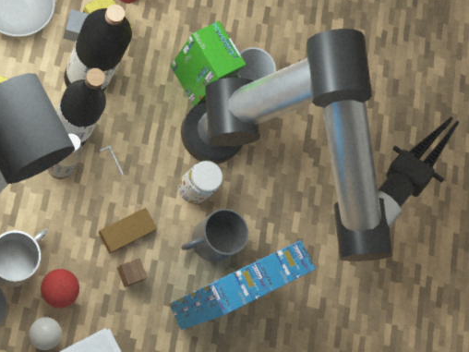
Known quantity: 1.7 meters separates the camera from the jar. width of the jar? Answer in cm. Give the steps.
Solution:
Depth ≈ 170.0 cm, as given
Opposite edges: (190, 170), (211, 194)
Apparent size = √((211 - 190)² + (194 - 170)²) = 32 px
Focal length ≈ 910 px
Physical size = depth · apparent size / focal length = 170.0 · 32 / 910 = 6.0 cm
